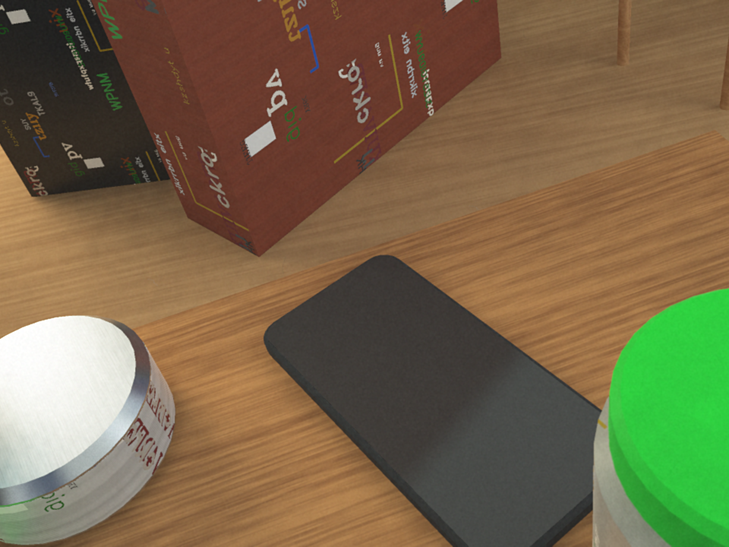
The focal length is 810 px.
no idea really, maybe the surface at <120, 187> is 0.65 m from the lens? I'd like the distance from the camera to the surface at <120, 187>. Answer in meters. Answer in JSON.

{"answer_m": 0.44}

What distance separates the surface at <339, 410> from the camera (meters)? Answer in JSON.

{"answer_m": 0.29}

